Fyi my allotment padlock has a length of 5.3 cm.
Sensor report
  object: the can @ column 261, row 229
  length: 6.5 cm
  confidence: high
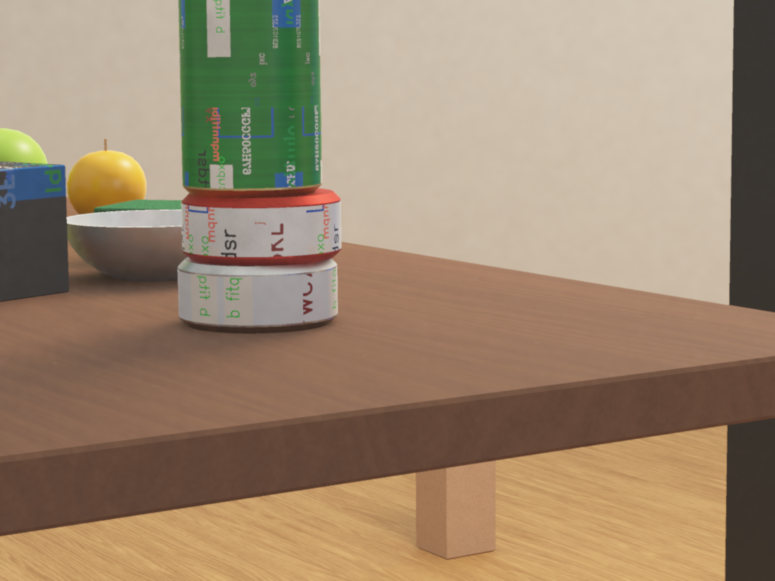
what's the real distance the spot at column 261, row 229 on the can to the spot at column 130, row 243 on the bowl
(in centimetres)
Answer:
A string stretched from the spot at column 261, row 229 on the can to the spot at column 130, row 243 on the bowl would measure 16.6 cm.
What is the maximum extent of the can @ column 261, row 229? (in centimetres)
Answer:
The longest visible dimension of the can @ column 261, row 229 is 6.5 cm.
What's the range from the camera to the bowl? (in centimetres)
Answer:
The distance between the lens and the bowl is 91.3 cm.
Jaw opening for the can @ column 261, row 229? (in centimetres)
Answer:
The width across the can @ column 261, row 229 works out to 2.7 cm.
